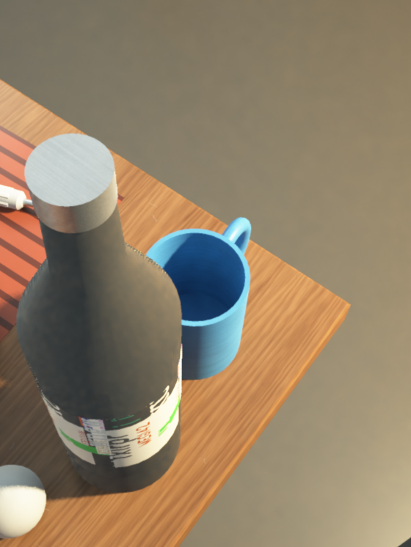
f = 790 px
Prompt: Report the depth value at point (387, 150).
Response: Estimated at 181.9 centimeters.

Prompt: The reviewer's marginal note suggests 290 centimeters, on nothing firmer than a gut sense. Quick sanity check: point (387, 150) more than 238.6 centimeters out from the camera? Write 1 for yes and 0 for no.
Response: 0

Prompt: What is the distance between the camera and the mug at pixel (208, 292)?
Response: It's 57 centimeters away.

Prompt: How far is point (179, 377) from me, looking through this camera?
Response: Estimated at 41.4 centimeters.

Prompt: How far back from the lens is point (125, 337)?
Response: Looks like 33.1 centimeters.

